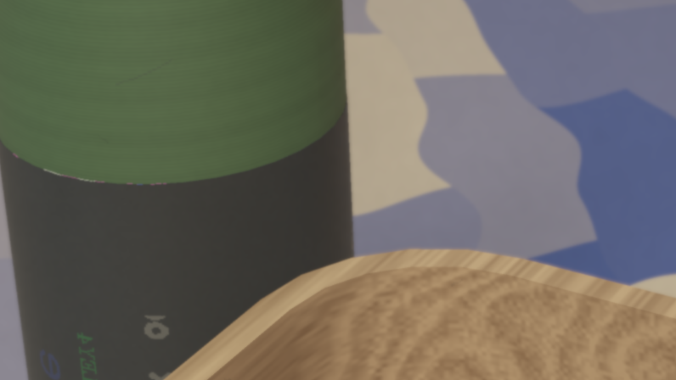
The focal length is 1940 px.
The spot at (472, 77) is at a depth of 51.1 cm.
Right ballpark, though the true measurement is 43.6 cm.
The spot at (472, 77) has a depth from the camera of 43.6 cm.
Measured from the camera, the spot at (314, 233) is 23.3 cm away.
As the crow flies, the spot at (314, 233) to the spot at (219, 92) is 2.5 cm.
